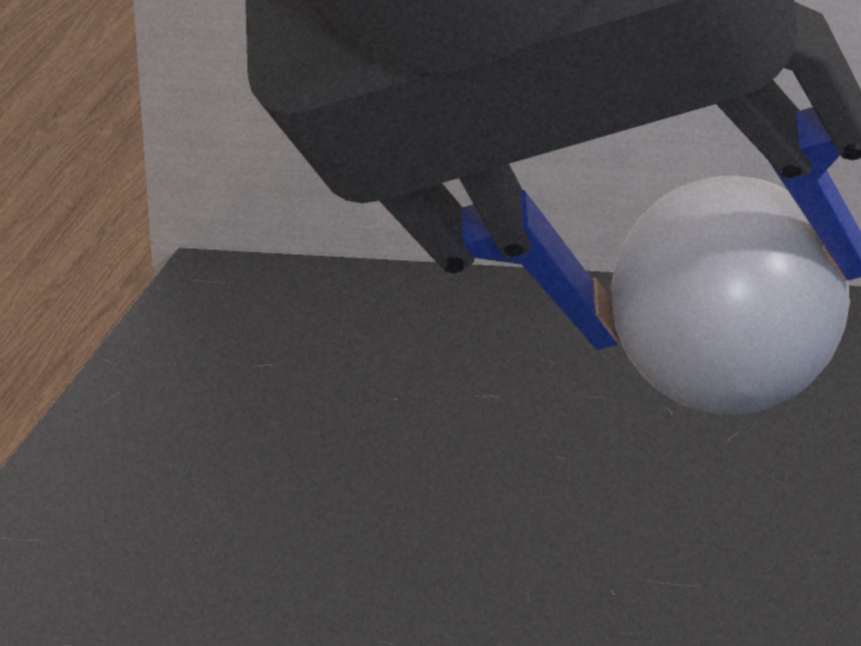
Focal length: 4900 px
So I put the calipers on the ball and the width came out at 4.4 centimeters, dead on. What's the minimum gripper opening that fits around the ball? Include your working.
True span ≈ 4.4 cm (from the question)
Answer: 4.4 cm
